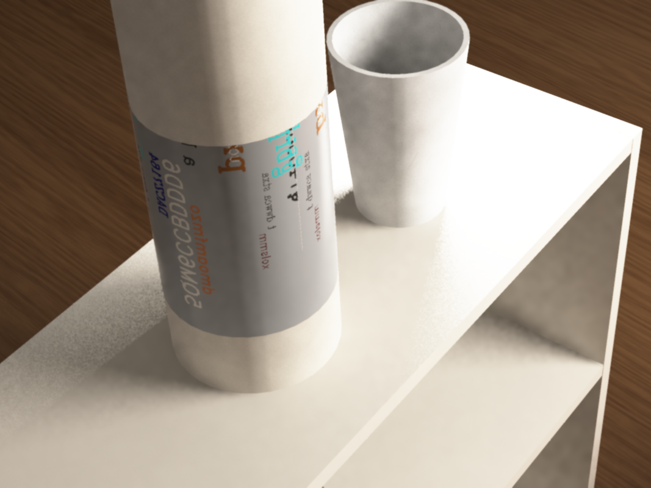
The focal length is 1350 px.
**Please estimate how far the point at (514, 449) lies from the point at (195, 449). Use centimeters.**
30.6

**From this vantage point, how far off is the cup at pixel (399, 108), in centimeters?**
68.7

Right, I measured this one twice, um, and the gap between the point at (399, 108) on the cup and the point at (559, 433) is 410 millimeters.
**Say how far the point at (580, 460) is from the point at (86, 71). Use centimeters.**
84.4

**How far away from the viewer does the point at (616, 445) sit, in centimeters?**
115.1

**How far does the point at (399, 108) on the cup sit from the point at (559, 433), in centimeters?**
41

